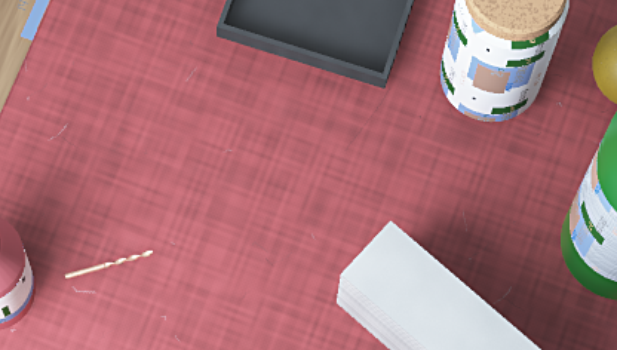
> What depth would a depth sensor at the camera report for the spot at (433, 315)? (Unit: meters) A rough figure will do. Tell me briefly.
Roughly 1.3 m.
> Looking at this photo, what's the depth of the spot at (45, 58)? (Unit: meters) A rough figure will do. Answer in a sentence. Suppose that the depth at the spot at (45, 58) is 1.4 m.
No need to estimate: it's 1.4 m.
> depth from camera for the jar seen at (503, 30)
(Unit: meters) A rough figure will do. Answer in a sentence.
The camera is 1.3 m from the jar seen at (503, 30).
